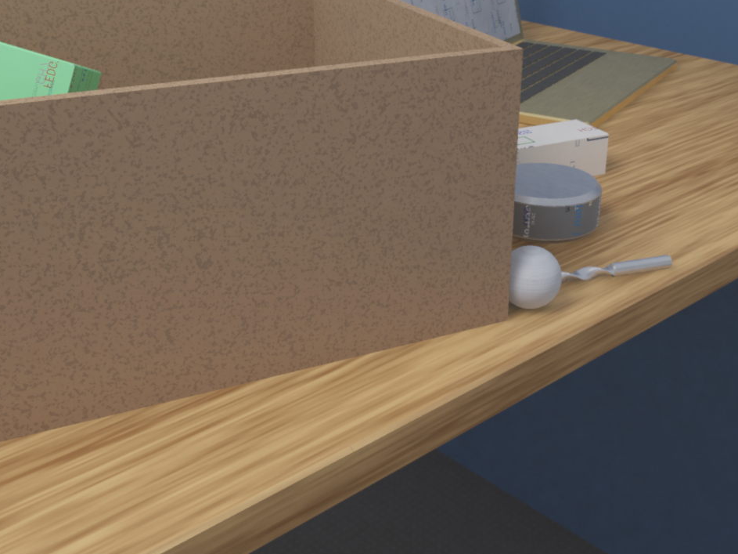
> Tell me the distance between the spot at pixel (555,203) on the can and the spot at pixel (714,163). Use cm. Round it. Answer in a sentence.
Measured point to point, the spot at pixel (555,203) on the can and the spot at pixel (714,163) are 25 centimetres apart.
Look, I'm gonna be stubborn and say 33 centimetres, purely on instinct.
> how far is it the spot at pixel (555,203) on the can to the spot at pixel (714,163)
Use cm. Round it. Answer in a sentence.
From the spot at pixel (555,203) on the can to the spot at pixel (714,163) it is 25 centimetres.
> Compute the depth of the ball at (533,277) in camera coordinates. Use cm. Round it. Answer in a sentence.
The camera is separated from the ball at (533,277) by 62 centimetres.
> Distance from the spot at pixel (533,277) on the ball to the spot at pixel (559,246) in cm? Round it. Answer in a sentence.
Measured in 3D, the distance from the spot at pixel (533,277) on the ball to the spot at pixel (559,246) is 12 centimetres.
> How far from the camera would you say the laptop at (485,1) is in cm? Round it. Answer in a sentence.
Measured from the camera, the laptop at (485,1) is 121 centimetres away.
